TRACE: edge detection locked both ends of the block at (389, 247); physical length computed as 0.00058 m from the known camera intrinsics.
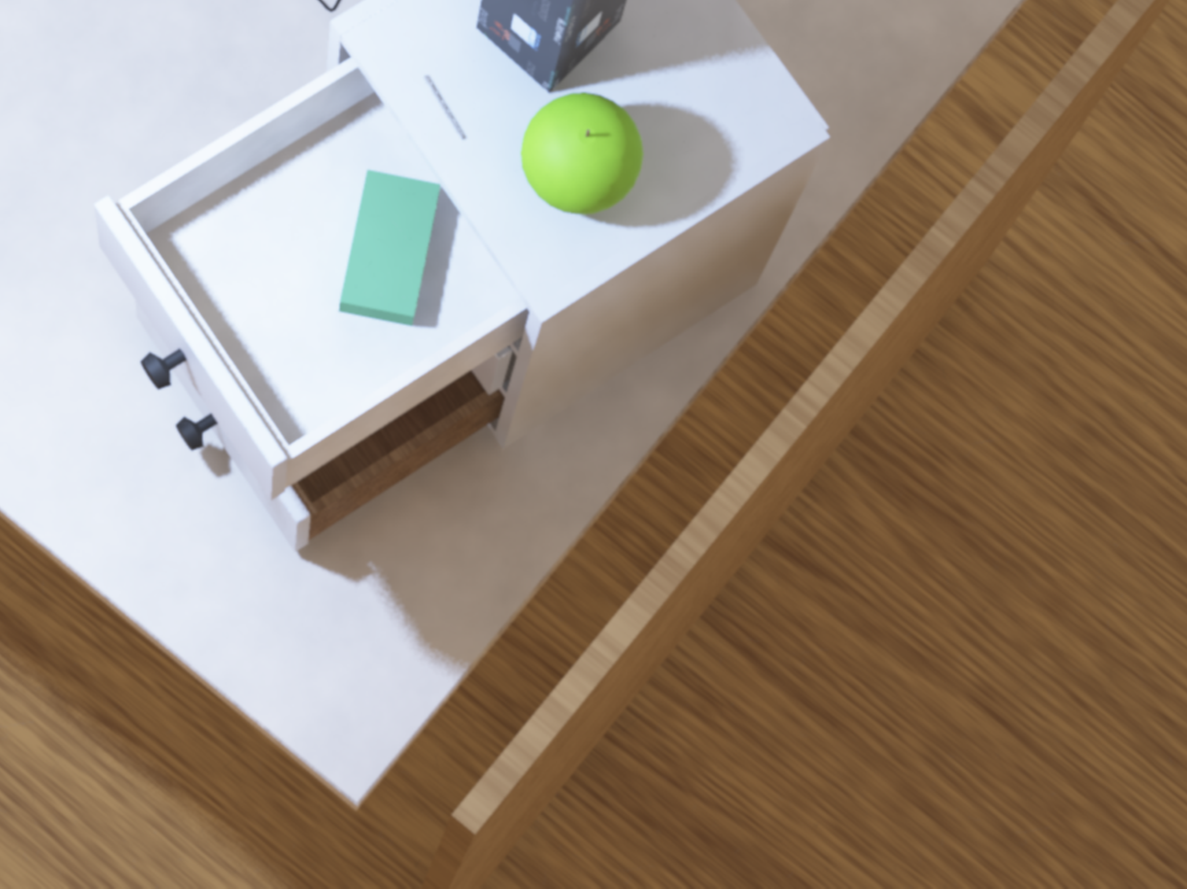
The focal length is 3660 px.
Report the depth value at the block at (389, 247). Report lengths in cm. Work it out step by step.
0.00058 m can't be right, so I'll go by the picture.
Real size ~ 10.5 cm
Opposite edges: (374, 319), (403, 178)
Size in pixels = sqrt((403 - 374)**2 + (319 - 178)**2) = 144 px
Distance = focal length * real size / size in pixels = 3660 * 10.5 / 144 = 266.9 cm
